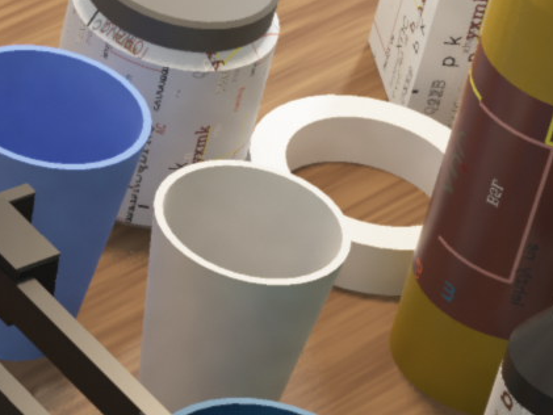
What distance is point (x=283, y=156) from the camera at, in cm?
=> 157.6
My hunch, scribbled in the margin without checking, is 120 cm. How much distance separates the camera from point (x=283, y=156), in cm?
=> 157.6
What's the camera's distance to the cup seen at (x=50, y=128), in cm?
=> 147.6
